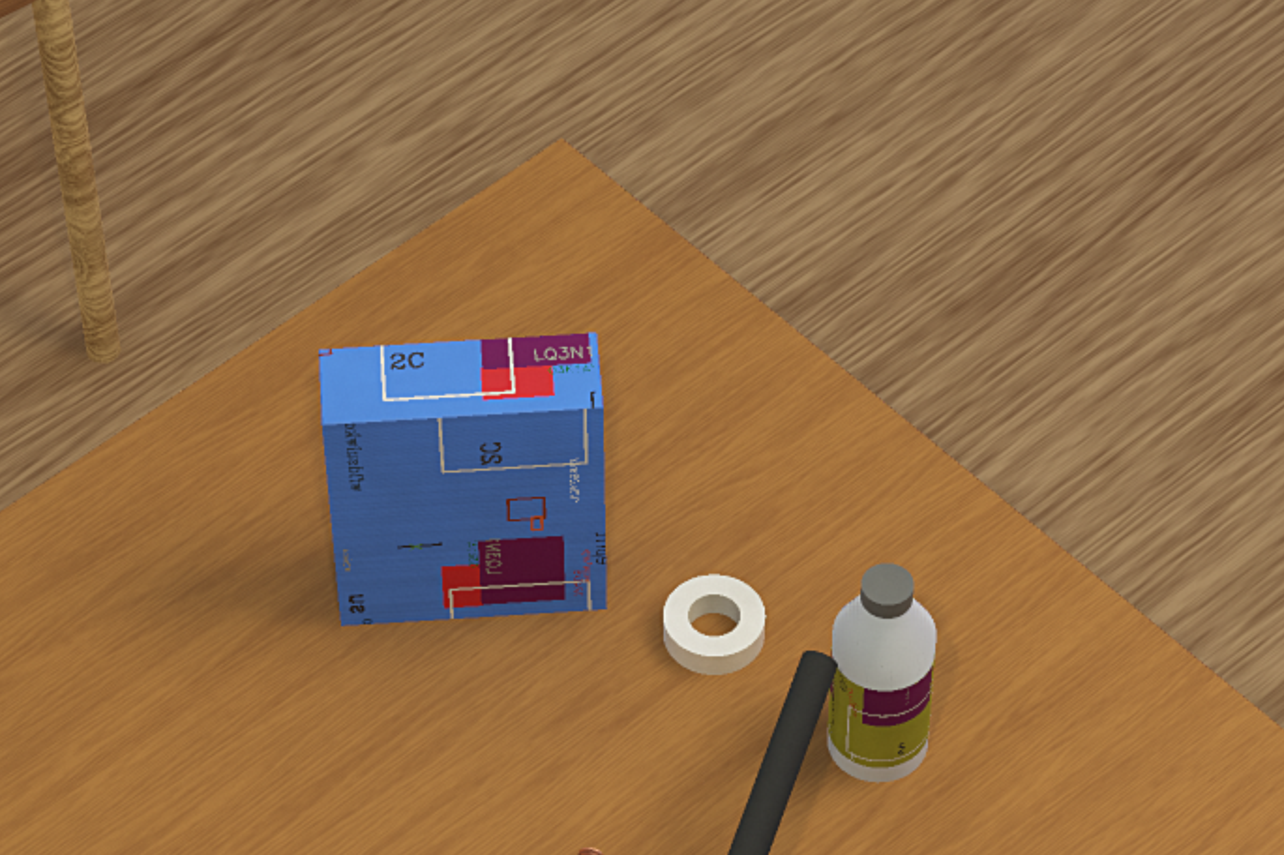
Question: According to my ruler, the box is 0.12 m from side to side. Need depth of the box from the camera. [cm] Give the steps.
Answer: Real span = 12.0 cm (from the question)
Edges: (329, 487), (602, 470)
Span in pixels = √((602 - 329)² + (487 - 470)²) = 274 px
Focal length ≈ 4520 px
Distance = focal length · real span / span in pixels = 4520 · 12.0 / 274 = 198.0 cm
